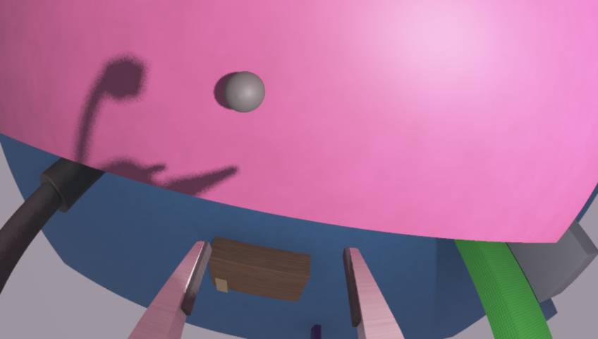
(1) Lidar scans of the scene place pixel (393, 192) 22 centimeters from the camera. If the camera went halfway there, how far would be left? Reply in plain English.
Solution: Going by the figure you gave, it's 11 centimeters.
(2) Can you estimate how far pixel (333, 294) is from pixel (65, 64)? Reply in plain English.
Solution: Measured point to point, pixel (65, 64) and pixel (333, 294) are 240.6 centimeters apart.
